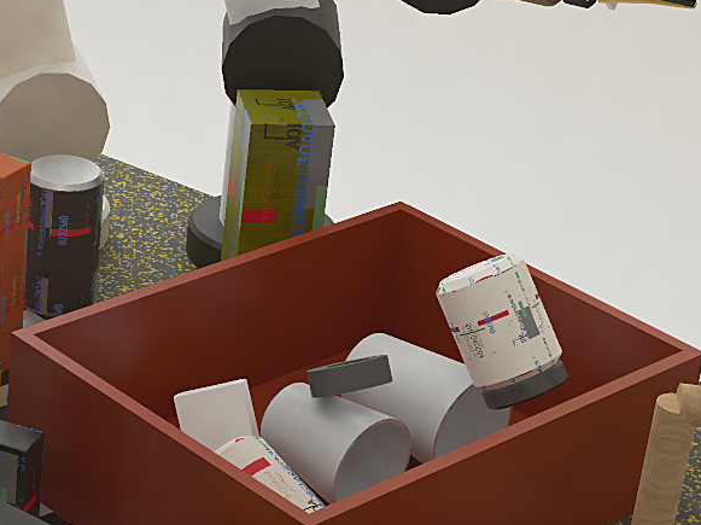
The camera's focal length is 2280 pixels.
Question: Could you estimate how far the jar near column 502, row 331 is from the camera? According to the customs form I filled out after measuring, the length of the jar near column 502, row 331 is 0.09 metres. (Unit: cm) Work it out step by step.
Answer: Physical span = 9.0 cm, as given
Endpoints: (474, 264), (530, 398)
Span in pixels = √((530 − 474)² + (398 − 264)²) = 145 px
Depth = focal length × physical span / span in pixels = 2280 × 9.0 / 145 = 141.5 cm
